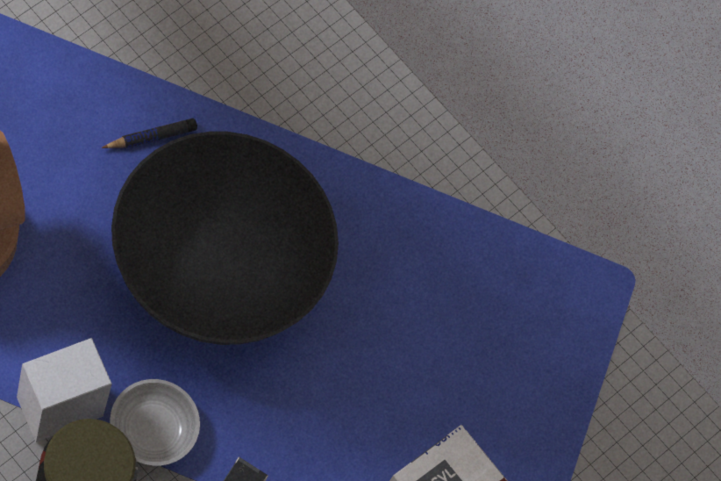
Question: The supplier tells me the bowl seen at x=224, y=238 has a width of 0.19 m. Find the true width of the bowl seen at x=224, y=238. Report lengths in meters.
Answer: 0.19

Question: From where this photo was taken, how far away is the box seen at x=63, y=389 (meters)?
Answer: 1.92

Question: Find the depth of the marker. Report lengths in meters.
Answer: 2.1

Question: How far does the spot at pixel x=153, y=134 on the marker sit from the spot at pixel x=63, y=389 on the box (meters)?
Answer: 0.29

